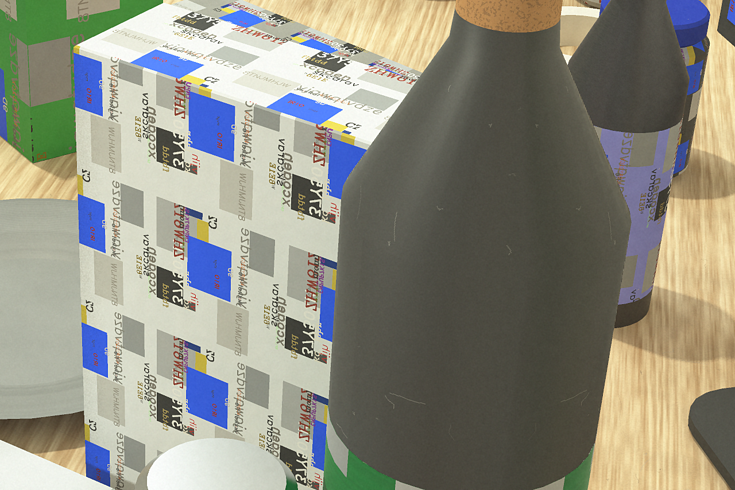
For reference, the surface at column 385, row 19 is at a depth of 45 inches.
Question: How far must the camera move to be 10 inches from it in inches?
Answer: 35 inches

